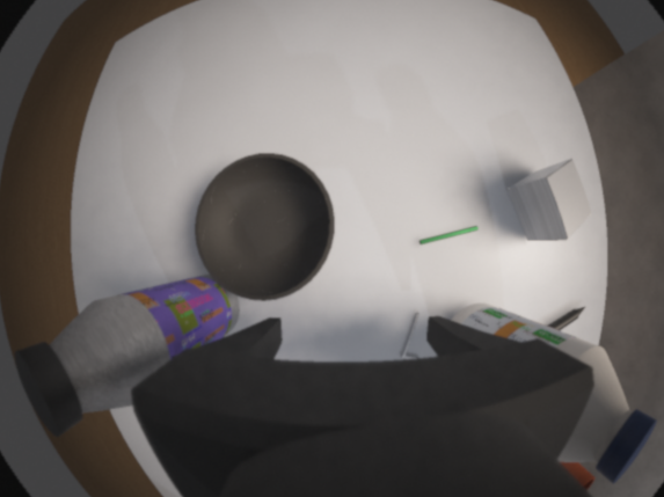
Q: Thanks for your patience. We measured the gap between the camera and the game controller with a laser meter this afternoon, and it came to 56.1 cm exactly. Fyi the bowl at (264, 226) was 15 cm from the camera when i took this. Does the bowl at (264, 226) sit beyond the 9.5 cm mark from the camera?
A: Yep
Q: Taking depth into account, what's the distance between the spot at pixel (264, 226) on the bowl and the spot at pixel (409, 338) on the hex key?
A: It comes to 11.9 cm.
